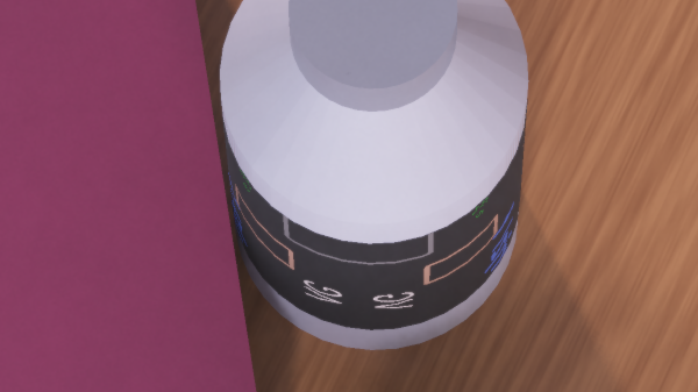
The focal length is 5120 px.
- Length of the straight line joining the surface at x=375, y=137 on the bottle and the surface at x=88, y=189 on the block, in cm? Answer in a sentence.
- From the surface at x=375, y=137 on the bottle to the surface at x=88, y=189 on the block it is 9 cm.
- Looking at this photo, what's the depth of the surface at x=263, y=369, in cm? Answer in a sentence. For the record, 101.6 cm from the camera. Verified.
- Measured from the camera, the surface at x=263, y=369 is 101.6 cm away.
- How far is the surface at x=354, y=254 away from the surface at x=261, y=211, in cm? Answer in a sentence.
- The direct distance between the surface at x=354, y=254 and the surface at x=261, y=211 works out to 2 cm.
